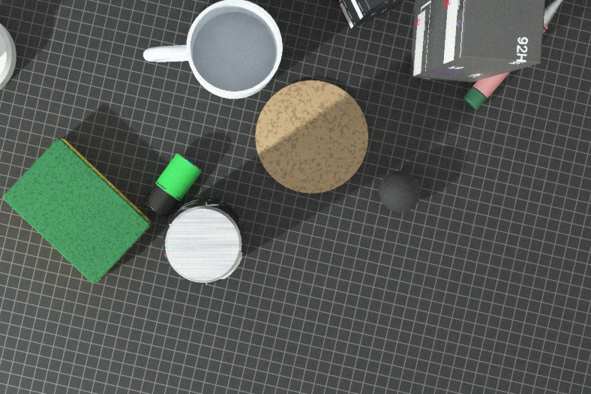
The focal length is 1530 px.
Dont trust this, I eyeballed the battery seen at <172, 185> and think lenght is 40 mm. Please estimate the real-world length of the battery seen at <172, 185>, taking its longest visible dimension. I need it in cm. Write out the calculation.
Distance from the camera ≈ 128.0 cm
Edge pixels: (154, 209), (190, 161)
Span in pixels = √((190 − 154)² + (209 − 161)²) = 60 px
Physical span = distance from the camera × span in pixels ÷ focal length = 128.0 × 60 ÷ 1530 = 5.0 cm
